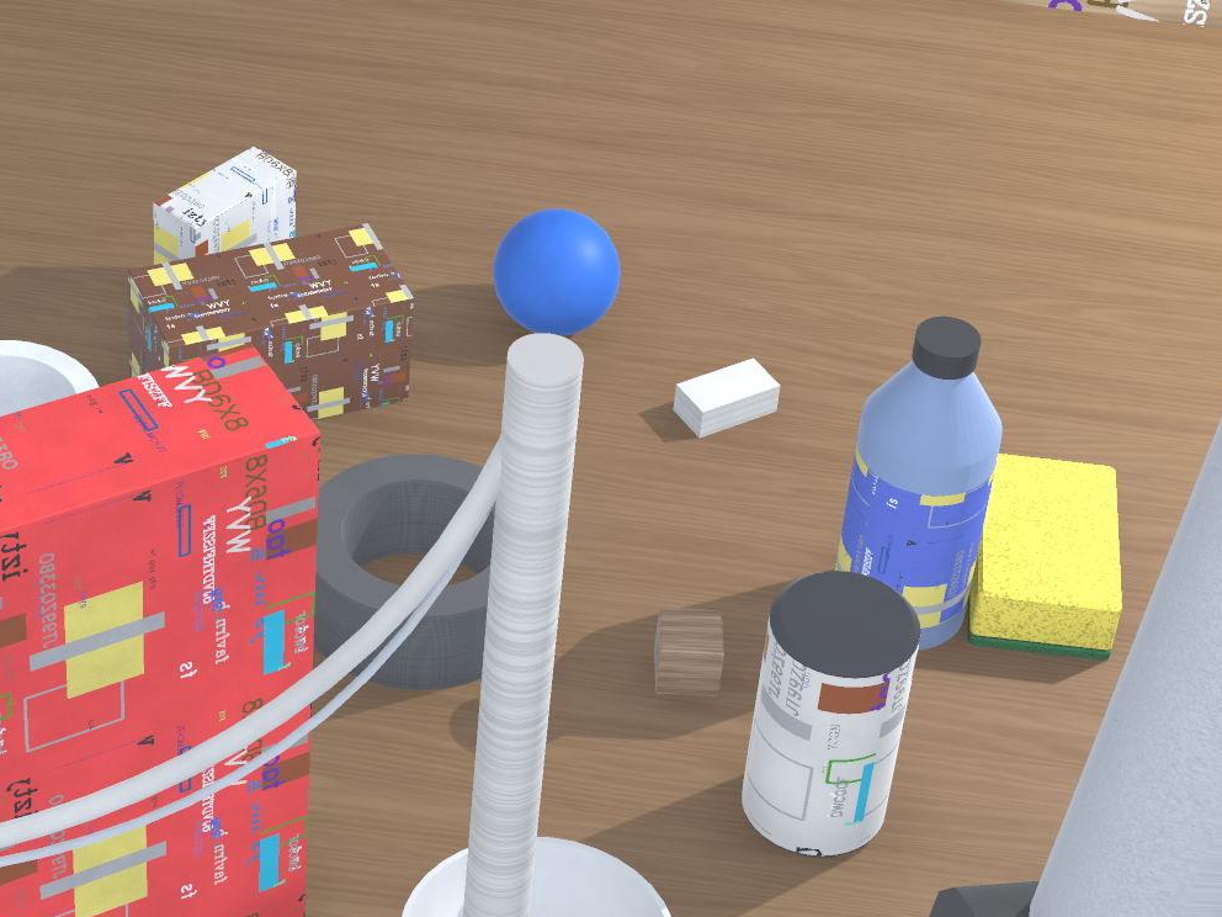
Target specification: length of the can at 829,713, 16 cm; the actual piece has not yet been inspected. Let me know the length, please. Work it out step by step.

Depth ≈ 150.1 cm
Endpoints: (806, 854), (853, 573)
Span in pixels = √((853 − 806)² + (854 − 573)²) = 285 px
Focal length ≈ 3390 px
True span = depth × span in pixels ÷ focal length = 150.1 × 285 ÷ 3390 = 12.6 cm
